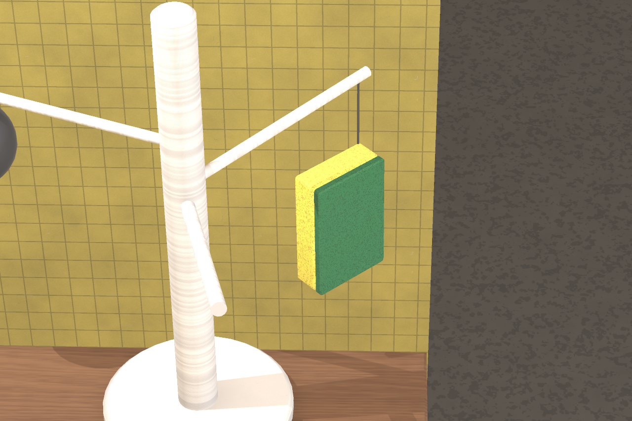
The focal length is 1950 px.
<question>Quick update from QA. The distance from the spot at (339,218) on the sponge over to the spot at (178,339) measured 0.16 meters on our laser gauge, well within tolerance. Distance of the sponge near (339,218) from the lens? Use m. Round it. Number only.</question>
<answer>1.55</answer>
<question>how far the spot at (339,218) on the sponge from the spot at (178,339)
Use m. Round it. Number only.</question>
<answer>0.16</answer>
